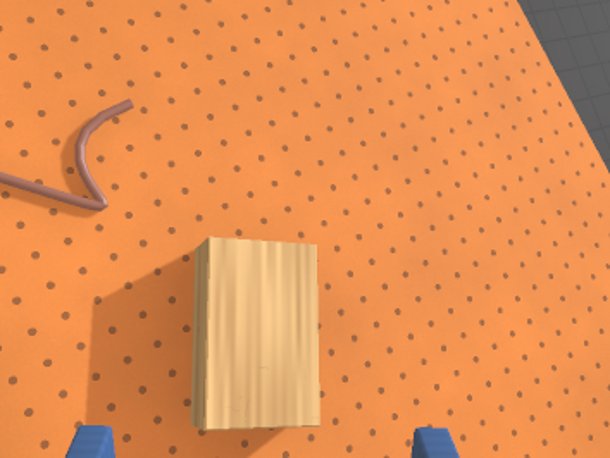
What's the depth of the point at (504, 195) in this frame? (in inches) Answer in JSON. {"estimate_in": 10.6}
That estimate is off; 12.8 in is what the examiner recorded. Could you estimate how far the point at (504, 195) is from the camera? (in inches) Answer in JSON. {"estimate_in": 12.8}
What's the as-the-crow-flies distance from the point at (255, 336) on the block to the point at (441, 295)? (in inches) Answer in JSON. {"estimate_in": 4.4}
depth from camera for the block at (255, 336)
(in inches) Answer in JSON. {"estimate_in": 8.9}
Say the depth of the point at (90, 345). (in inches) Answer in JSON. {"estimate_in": 9}
